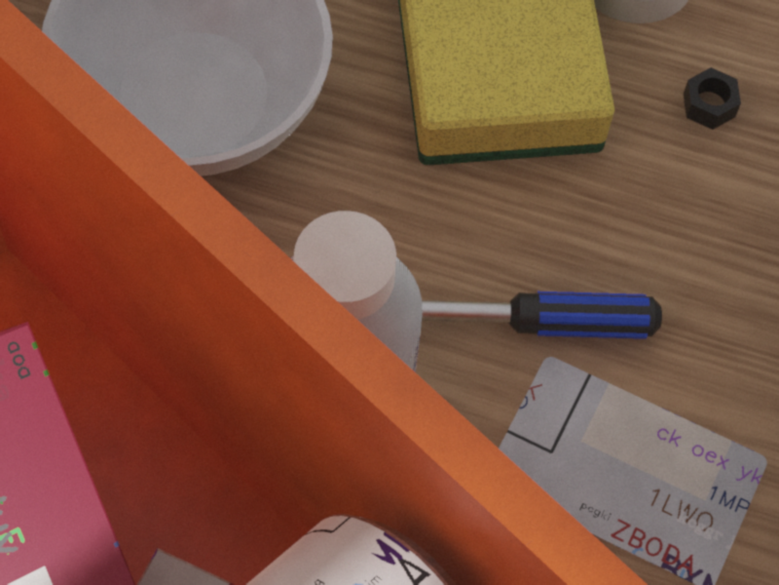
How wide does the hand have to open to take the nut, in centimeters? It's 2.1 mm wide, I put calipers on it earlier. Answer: Roughly 2.1 cm. The 2.1 mm figure must have the wrong number or unit.
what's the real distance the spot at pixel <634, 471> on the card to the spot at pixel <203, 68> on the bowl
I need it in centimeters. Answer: ~22.6 cm
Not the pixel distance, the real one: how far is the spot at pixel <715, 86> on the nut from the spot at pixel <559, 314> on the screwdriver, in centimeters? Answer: ~12.4 cm
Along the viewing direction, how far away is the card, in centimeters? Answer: ~59.1 cm
